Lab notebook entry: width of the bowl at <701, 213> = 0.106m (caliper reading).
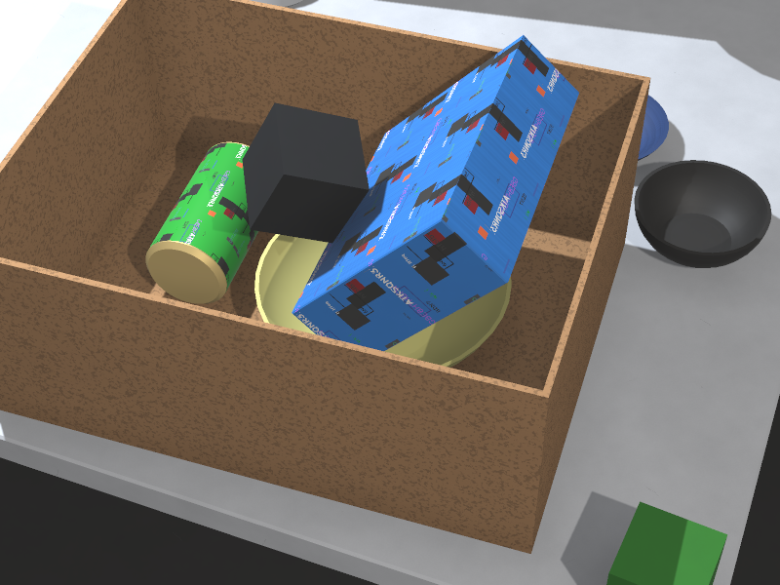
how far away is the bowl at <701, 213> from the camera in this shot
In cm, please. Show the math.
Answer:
Actual size ≈ 10.6 cm, as given
Edges: (636, 214), (770, 214)
Apparent size = 770 − 636 = 134 px
Focal length ≈ 1420 px
Depth = focal length × actual size / apparent size = 1420 × 10.6 / 134 = 112.3 cm
